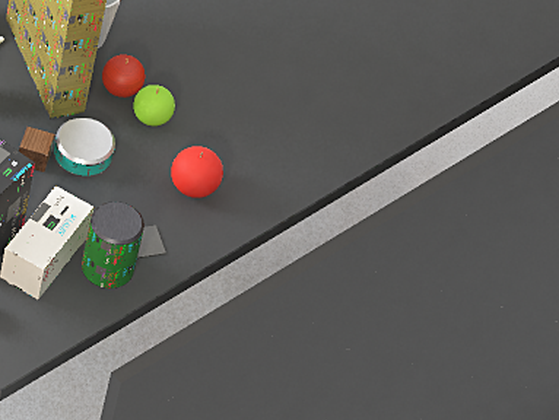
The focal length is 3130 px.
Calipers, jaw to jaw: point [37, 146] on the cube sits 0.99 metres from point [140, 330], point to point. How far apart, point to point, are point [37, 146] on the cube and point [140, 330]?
A straight line from point [37, 146] on the cube to point [140, 330] would be 0.99 metres long.

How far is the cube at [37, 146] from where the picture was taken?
The depth of the cube at [37, 146] is 4.43 metres.

